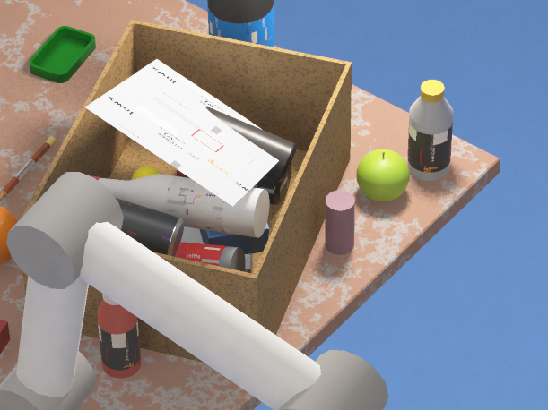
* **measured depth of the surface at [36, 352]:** 8.2 ft
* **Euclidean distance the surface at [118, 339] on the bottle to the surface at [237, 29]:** 1.7 ft
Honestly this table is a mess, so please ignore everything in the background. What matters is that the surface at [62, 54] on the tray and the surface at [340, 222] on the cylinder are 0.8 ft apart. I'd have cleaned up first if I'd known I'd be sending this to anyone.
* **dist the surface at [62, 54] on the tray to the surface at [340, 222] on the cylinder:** 0.8 ft
